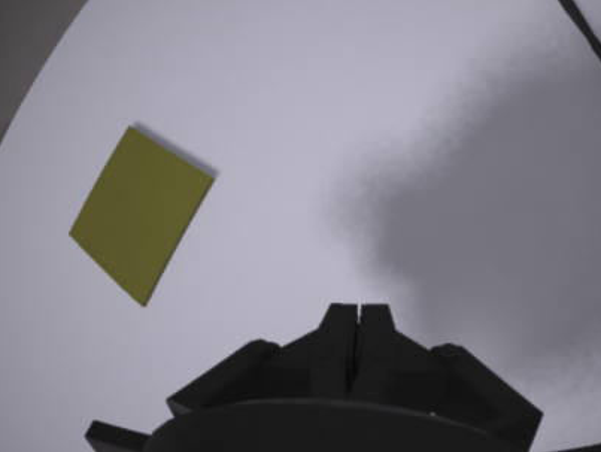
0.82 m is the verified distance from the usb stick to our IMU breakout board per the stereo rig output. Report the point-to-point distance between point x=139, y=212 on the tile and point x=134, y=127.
approx. 0.045 m

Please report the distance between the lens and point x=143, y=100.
approx. 0.2 m

